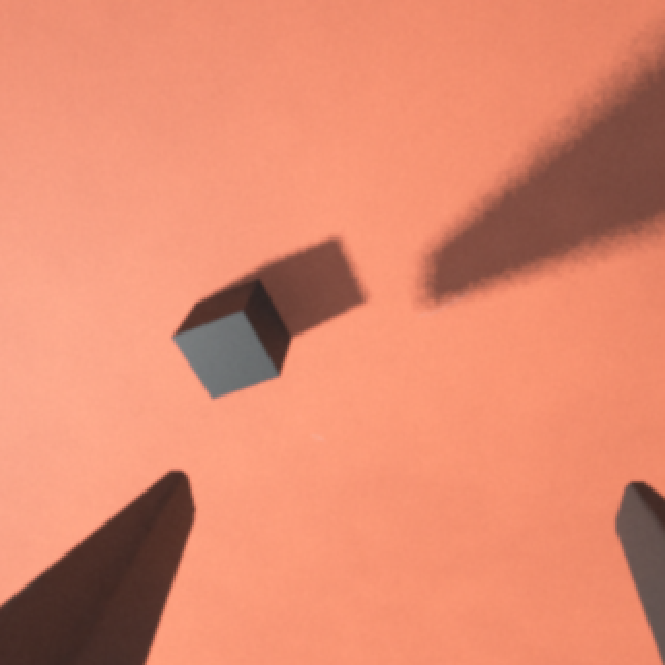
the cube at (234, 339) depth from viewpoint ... 13.9 centimeters.
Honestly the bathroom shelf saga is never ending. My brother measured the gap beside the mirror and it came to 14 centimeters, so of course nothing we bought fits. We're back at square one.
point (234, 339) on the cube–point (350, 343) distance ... 3.5 centimeters.
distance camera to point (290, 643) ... 22.8 centimeters.
